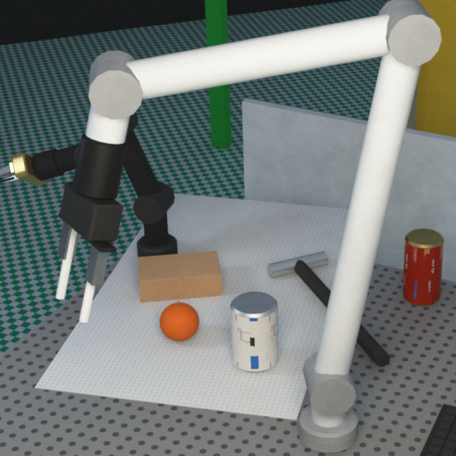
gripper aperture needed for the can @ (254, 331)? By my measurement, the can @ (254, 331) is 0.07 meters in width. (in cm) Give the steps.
True span = 7.0 cm (as stated)
So the width is 7.0 cm.
